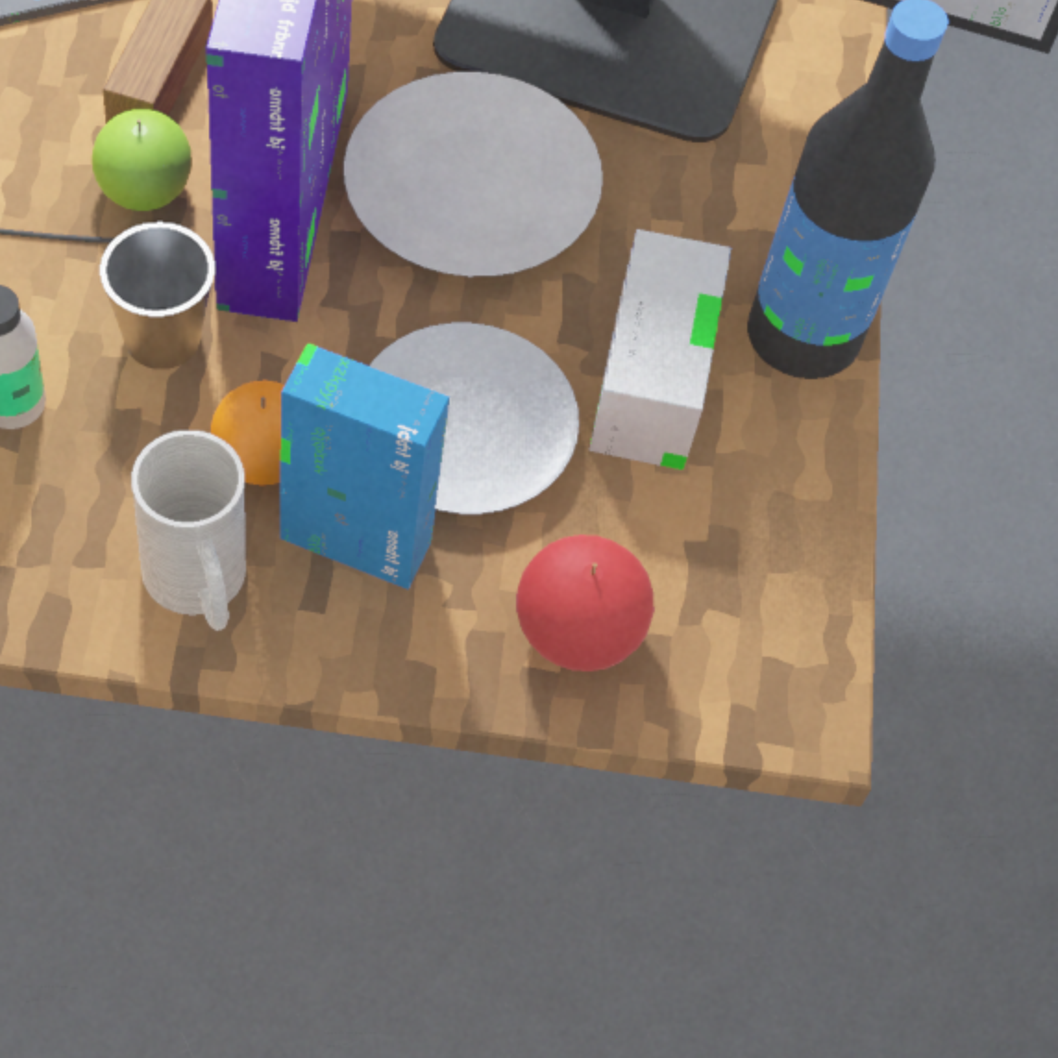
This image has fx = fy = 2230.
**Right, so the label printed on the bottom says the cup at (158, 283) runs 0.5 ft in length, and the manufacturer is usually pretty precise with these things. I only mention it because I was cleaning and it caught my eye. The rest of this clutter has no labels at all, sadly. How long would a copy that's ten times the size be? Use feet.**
5 ft

